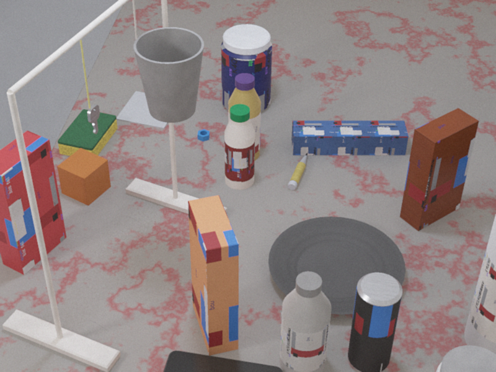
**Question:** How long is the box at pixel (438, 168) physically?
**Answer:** ~17.9cm.

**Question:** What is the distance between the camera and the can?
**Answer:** ~99.7cm.

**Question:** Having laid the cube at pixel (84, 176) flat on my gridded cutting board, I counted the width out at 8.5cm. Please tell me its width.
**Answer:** 8.5cm.

